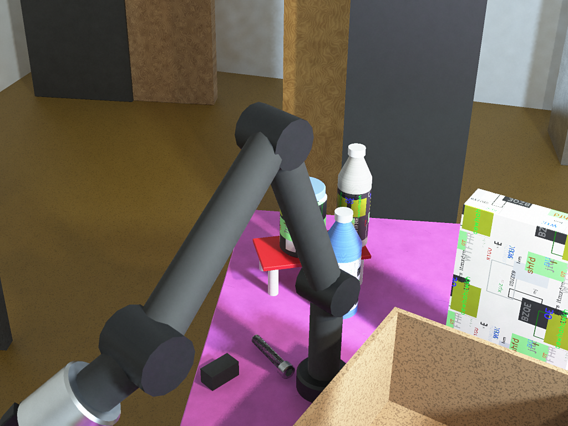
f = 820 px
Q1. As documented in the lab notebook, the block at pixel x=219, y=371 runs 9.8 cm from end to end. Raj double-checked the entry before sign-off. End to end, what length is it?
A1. 9.8 cm

